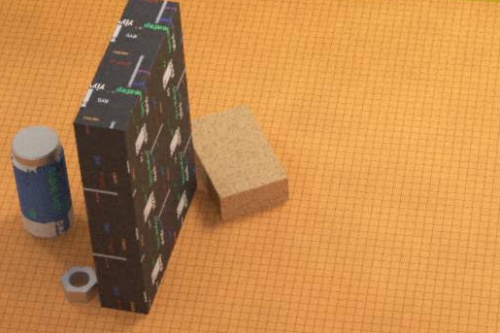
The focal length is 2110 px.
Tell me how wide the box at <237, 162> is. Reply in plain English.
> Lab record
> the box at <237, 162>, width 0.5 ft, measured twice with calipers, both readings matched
0.5 ft wide.
